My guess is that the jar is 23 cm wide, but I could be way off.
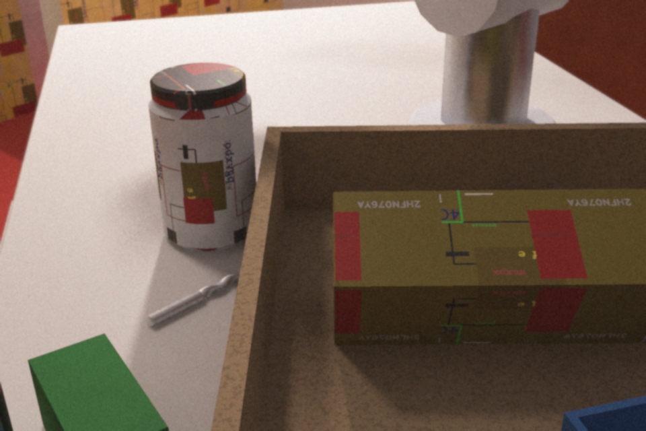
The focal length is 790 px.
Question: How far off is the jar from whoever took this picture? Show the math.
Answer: Real size ~ 7.5 cm
Opposite edges: (155, 160), (254, 153)
Size in the image = sqrt((254 - 155)**2 + (160 - 153)**2) = 99 px
Distance from the camera = focal length * real size / size in the image = 790 * 7.5 / 99 = 59.8 cm
